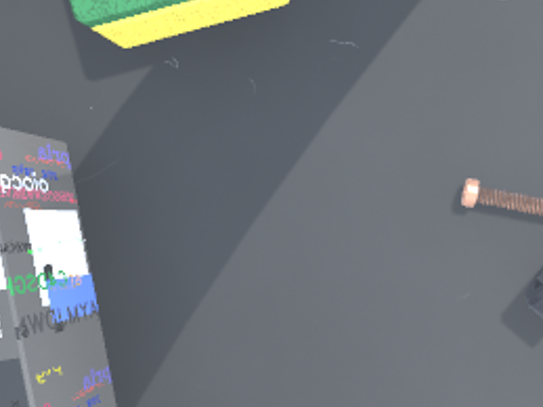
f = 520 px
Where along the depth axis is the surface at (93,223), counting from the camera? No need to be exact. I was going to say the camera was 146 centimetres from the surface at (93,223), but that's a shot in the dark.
20 centimetres
